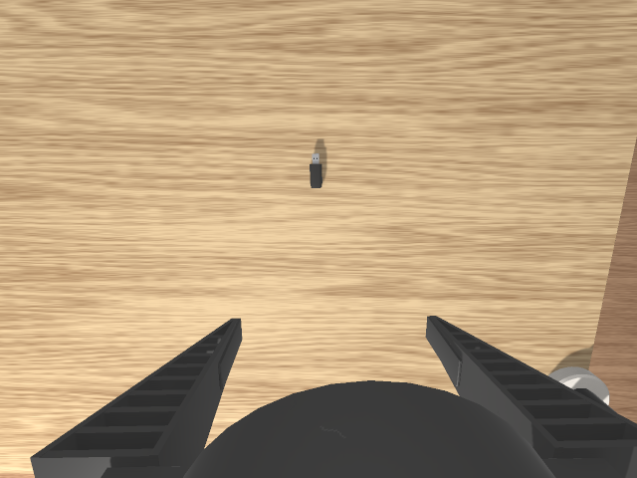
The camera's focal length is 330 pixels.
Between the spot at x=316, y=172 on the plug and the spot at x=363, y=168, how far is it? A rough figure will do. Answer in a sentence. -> Going straight from the spot at x=316, y=172 on the plug to the spot at x=363, y=168 covers 2 inches.
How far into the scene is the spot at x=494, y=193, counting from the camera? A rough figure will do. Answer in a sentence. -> In camera coordinates, the spot at x=494, y=193 has a depth of 16 inches.
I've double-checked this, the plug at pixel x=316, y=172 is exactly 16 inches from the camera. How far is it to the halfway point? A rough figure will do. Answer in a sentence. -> That would be 8 inches.
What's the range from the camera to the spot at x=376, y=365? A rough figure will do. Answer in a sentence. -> Relative to the camera, the spot at x=376, y=365 sits at a depth of 19 inches.
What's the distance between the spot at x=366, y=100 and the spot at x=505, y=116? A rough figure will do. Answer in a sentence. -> The segment joining the spot at x=366, y=100 and the spot at x=505, y=116 has a length of 7 inches.
